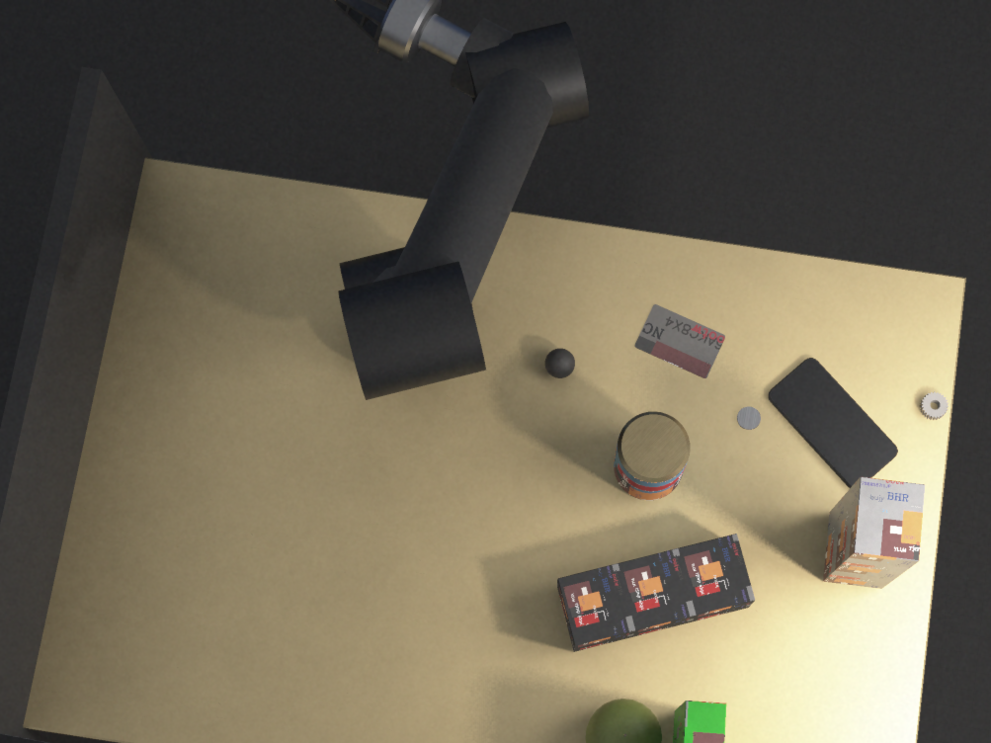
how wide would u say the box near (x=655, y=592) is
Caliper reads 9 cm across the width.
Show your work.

True span = 9.0 cm, as given
No estimate is needed, so the answer is 9.0 cm.
